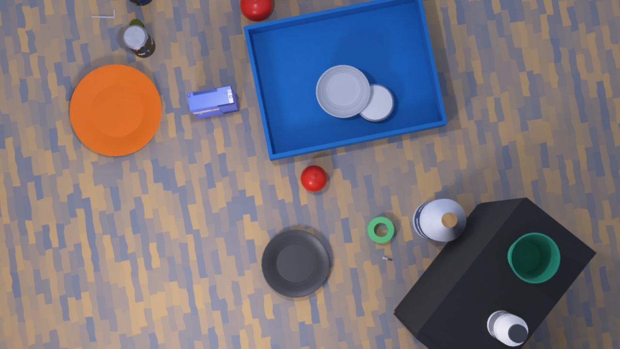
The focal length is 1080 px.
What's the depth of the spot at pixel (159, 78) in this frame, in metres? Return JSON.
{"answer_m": 2.46}
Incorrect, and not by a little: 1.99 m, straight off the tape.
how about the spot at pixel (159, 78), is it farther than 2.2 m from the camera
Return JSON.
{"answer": false}
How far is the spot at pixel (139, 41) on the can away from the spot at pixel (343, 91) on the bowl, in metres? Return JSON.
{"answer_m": 0.37}
